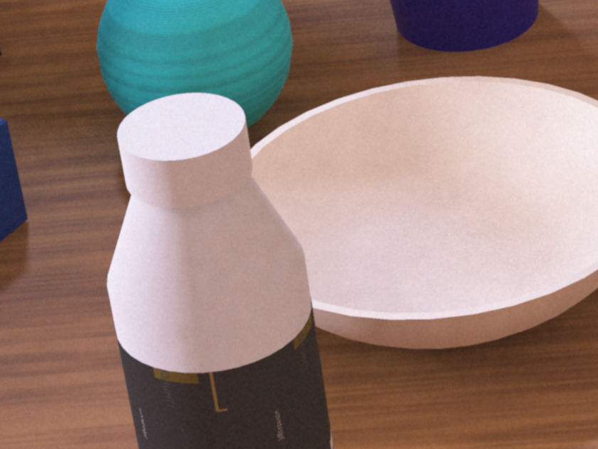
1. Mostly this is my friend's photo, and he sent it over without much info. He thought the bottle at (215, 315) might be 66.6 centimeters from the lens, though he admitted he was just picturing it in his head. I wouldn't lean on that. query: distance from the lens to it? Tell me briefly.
63.9 centimeters from the camera.
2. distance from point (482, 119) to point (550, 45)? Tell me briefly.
Roughly 8.6 centimeters.
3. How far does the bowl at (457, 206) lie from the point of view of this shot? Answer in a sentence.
The camera is 83.1 centimeters from the bowl at (457, 206).
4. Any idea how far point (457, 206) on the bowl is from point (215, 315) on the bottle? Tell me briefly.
Around 20.6 centimeters.
